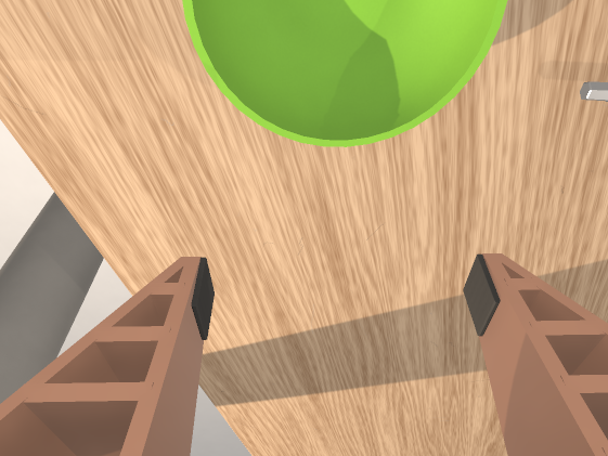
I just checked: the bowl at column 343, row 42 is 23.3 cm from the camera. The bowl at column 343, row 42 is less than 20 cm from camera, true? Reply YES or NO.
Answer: NO
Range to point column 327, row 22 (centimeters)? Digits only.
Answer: 22.6
